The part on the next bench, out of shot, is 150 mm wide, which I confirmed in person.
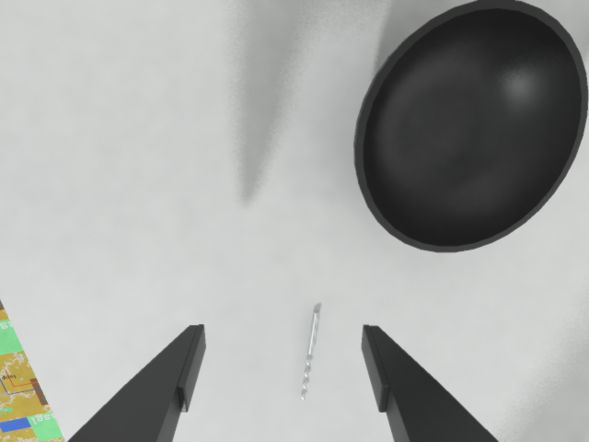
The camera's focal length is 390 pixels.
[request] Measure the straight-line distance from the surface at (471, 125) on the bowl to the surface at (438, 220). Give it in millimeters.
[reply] 45
